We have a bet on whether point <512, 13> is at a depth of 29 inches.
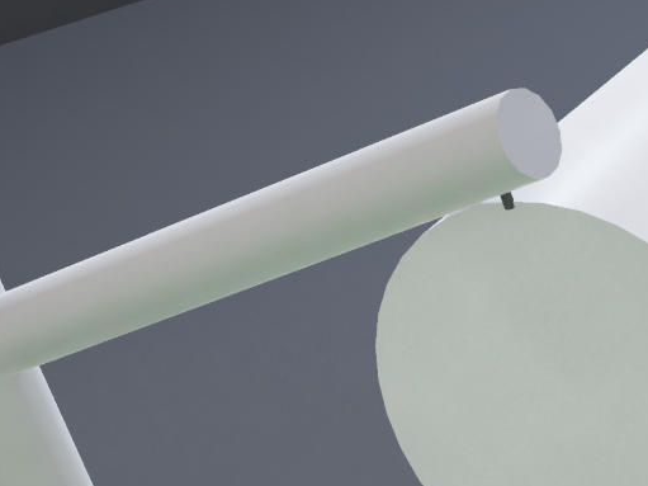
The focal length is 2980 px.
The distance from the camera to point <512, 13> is 49.1 inches.
